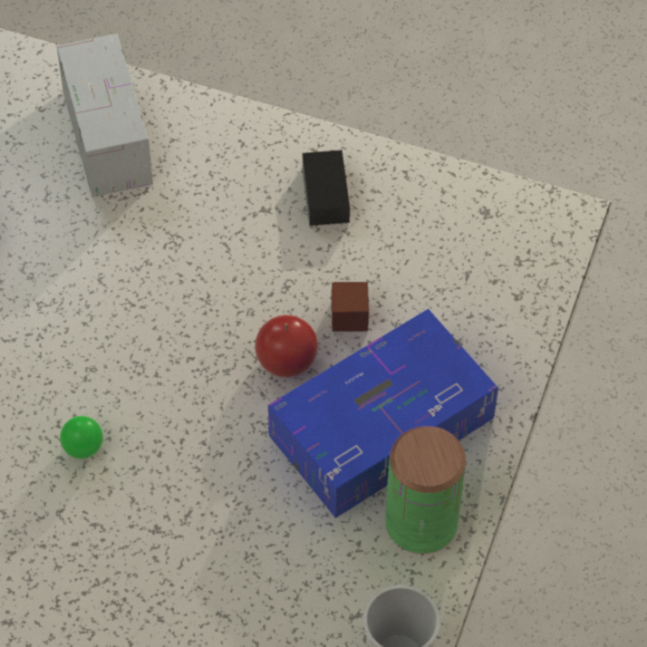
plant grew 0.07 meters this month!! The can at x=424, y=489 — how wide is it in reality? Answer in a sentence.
The width across the can at x=424, y=489 works out to 0.06 meters.
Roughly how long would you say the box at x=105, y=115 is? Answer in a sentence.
The overall length of the box at x=105, y=115 works out to 0.16 meters.
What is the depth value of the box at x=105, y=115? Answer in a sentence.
Measured from the camera, the box at x=105, y=115 is 2.11 meters away.
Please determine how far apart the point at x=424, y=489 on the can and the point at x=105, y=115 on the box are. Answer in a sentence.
The distance from the point at x=424, y=489 on the can to the point at x=105, y=115 on the box is 0.54 meters.
